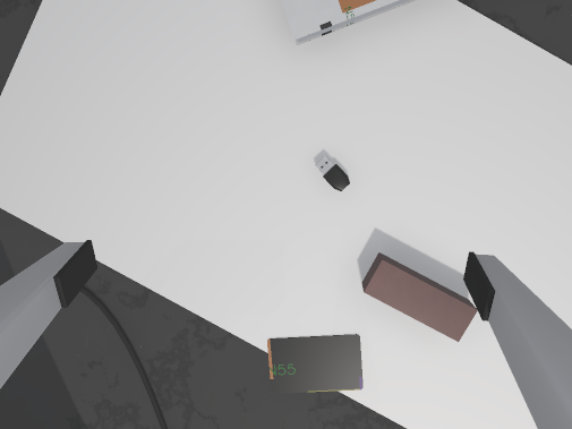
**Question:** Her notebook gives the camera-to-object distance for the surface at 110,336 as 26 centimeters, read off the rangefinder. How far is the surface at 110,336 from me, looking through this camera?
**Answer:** 26 centimeters

